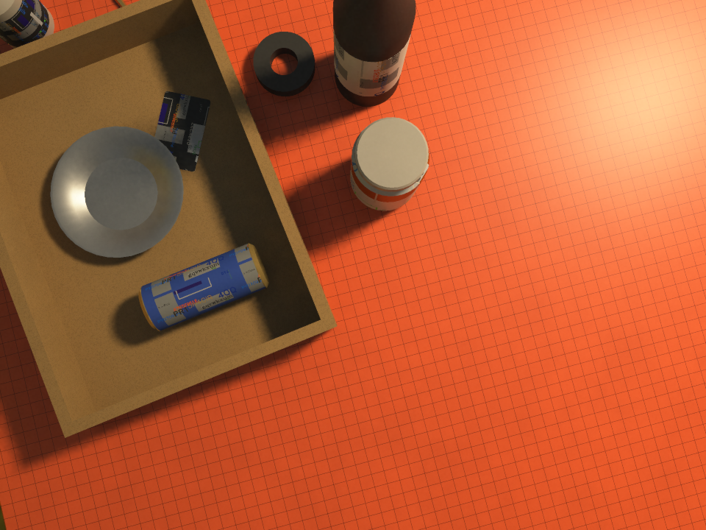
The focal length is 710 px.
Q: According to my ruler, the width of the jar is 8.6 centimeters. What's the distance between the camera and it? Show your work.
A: Physical size = 8.6 cm (your figure)
Edge pixels: (353, 146), (421, 180)
Apparent size = sqrt((421 - 353)^2 + (180 - 146)^2) = 76 px
Distance from the camera = focal length * physical size / apparent size = 710 * 8.6 / 76 = 80.3 cm
